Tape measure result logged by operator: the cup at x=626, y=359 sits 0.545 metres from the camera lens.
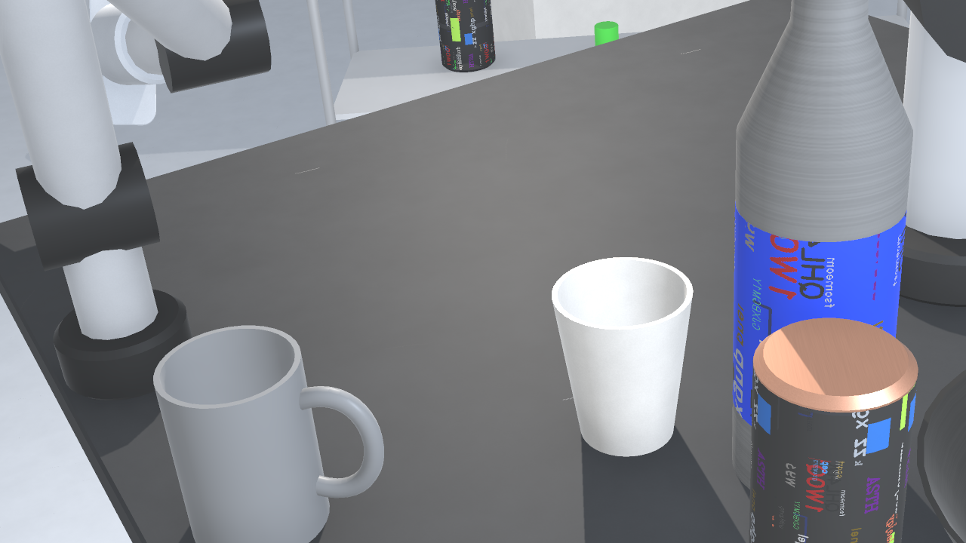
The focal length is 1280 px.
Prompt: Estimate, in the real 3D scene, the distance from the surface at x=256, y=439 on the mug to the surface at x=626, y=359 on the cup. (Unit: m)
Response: 0.159 metres

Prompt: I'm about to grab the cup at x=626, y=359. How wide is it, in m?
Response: 0.053 metres

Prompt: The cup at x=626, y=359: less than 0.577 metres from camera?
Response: Yep

